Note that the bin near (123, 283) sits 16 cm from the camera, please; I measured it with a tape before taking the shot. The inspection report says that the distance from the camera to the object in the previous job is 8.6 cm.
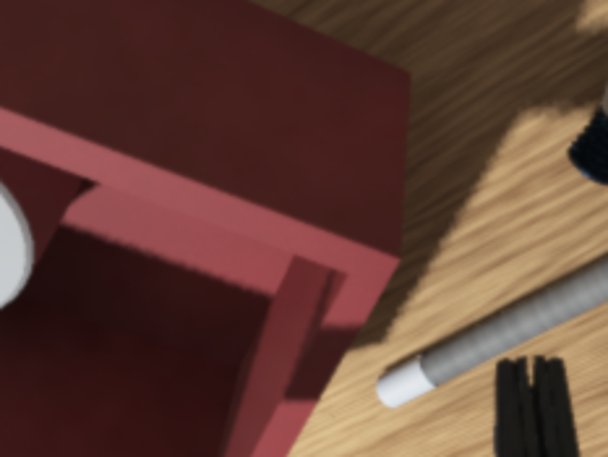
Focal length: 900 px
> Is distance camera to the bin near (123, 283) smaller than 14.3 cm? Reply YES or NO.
NO
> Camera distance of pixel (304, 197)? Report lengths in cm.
9.9
